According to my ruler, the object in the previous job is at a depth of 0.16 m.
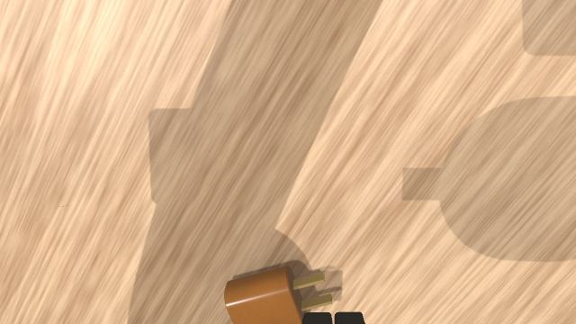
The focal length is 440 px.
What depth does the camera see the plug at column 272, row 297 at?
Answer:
It's roughly 0.204 m from the lens.
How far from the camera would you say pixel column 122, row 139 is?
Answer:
0.202 m or so.
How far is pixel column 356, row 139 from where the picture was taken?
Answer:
The depth is 0.198 m.
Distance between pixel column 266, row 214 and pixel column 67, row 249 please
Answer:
Roughly 0.103 m in a straight line.
